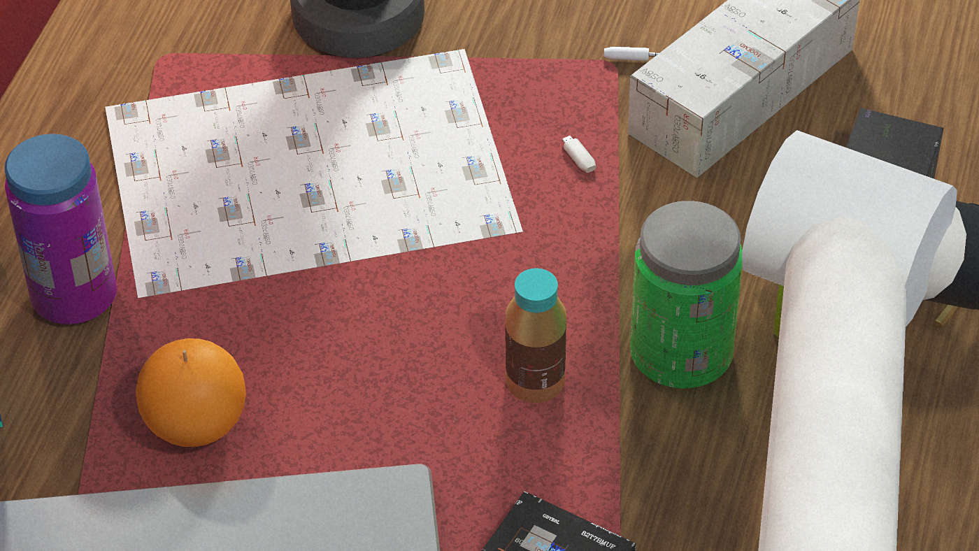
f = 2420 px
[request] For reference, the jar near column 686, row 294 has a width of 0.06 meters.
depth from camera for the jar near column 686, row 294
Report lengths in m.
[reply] 1.35 meters
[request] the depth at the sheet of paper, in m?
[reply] 1.53 meters
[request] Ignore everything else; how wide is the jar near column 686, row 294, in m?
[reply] 0.06 meters
